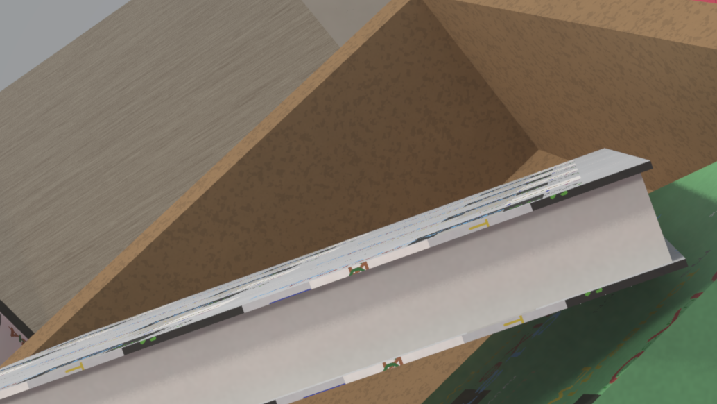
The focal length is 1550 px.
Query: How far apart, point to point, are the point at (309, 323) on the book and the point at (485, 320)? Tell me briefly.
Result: About 2.2cm.
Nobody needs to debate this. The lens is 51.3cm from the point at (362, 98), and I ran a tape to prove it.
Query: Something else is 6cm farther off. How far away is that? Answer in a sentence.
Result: Going by the figure you gave, it's 57.3cm.
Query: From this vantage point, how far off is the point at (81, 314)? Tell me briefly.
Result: 49.3cm.
